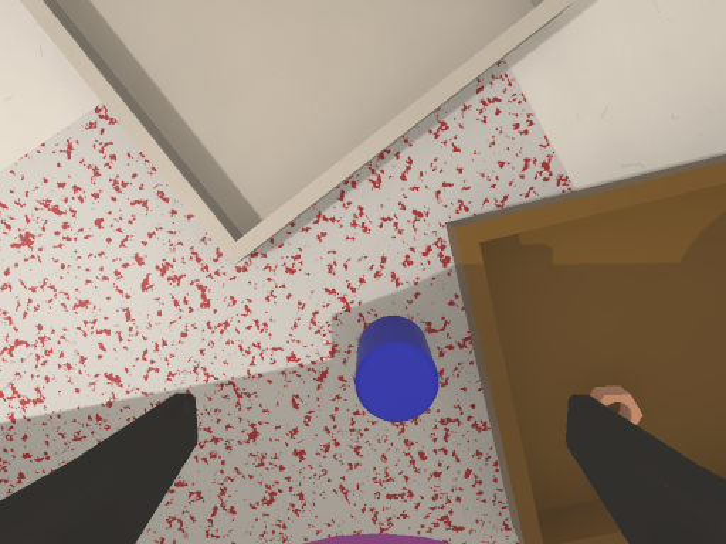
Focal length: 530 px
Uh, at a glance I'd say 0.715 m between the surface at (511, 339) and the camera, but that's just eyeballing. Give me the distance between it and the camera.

around 0.193 m

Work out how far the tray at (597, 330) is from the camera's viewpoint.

around 0.192 m

